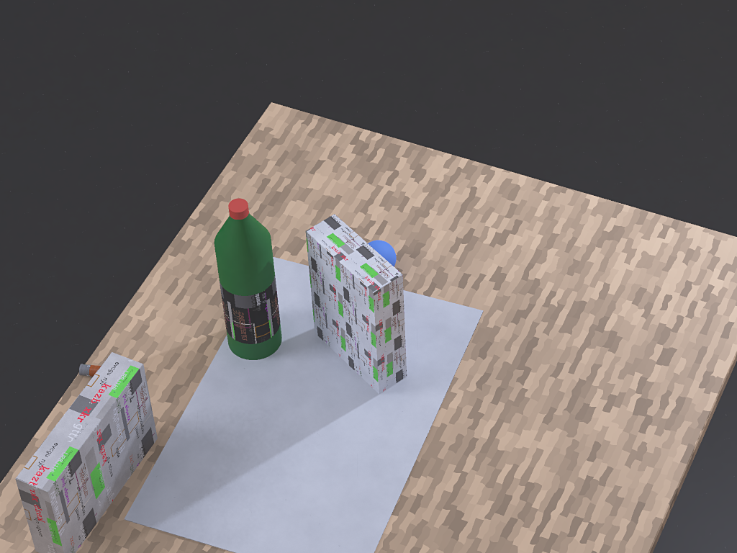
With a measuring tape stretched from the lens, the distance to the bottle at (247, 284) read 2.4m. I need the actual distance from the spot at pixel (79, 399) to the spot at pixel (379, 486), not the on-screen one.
0.36m

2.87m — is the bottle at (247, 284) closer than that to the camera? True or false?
true

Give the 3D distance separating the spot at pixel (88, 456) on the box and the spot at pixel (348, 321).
0.36m

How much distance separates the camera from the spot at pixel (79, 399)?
2.29m

